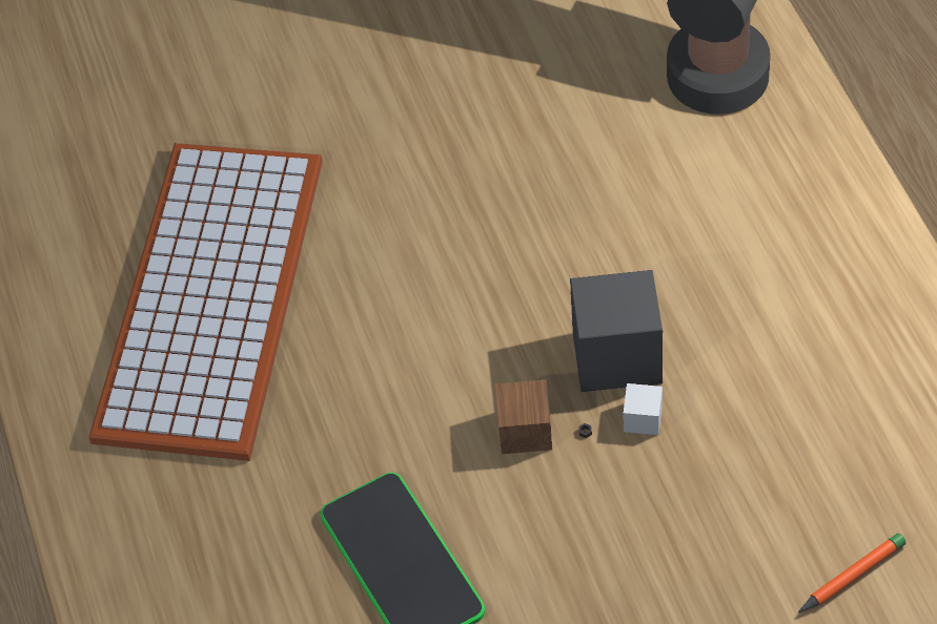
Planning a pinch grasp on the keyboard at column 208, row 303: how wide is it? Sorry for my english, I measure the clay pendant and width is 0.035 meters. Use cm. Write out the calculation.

Depth ~ 193.6 cm
Opposite edges: (134, 281), (284, 318)
Size in pixels = sqrt((284 - 134)**2 + (318 - 281)**2) = 154 px
Focal length ~ 2370 px
Actual size = depth * size in pixels / focal length = 193.6 * 154 / 2370 = 12.6 cm
